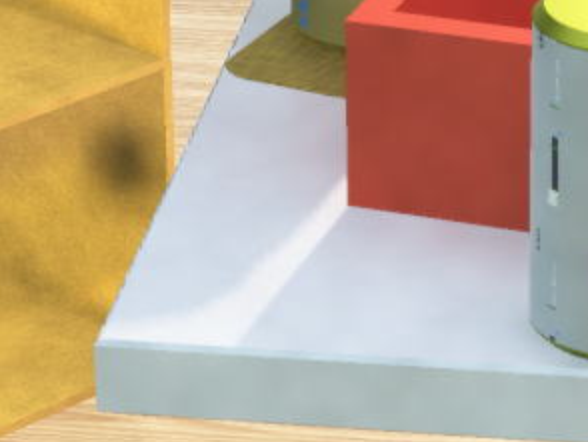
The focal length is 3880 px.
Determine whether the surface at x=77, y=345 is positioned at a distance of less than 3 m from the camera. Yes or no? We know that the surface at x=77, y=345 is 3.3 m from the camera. no
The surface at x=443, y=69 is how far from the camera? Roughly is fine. 1.7 m
